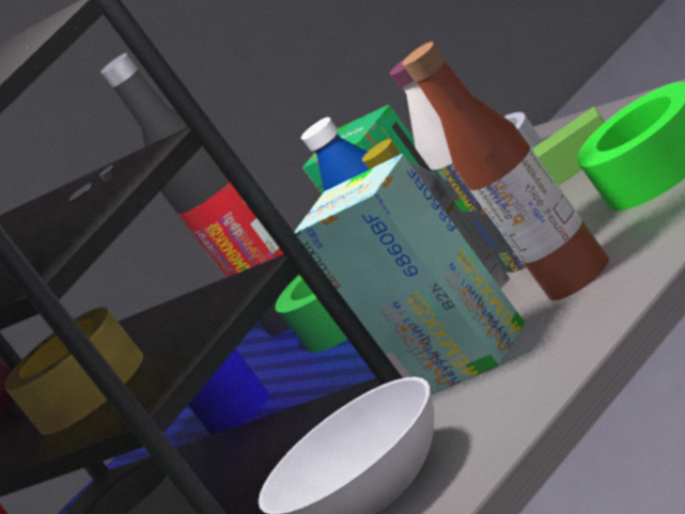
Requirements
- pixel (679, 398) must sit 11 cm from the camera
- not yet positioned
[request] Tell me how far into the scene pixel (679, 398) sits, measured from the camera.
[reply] ~424 cm
